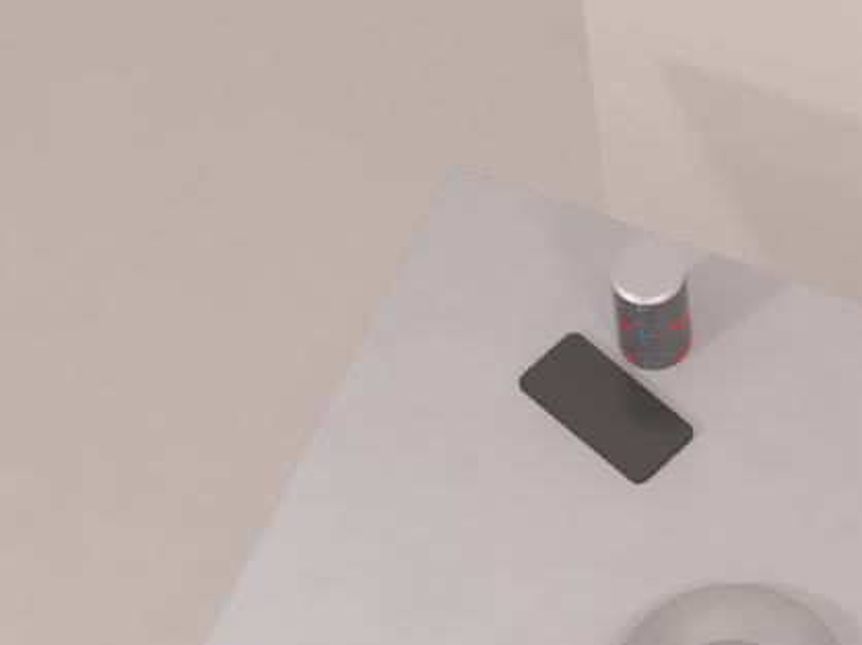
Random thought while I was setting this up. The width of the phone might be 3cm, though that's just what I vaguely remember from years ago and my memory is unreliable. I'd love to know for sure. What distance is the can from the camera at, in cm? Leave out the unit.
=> 484
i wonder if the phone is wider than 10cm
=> no
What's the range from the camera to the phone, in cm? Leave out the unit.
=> 492
